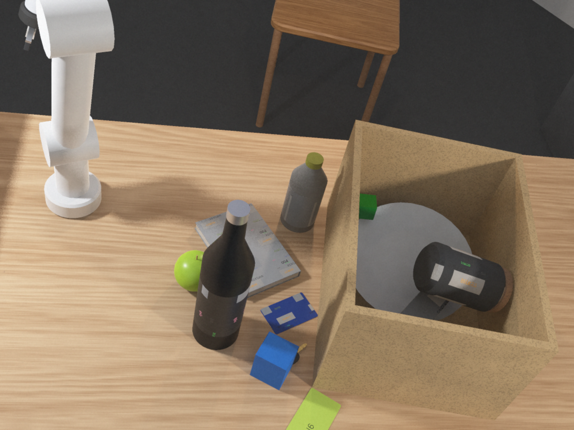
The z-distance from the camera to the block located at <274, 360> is 1031 mm.
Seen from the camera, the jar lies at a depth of 1063 mm.
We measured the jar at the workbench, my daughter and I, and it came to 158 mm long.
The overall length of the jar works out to 158 mm.
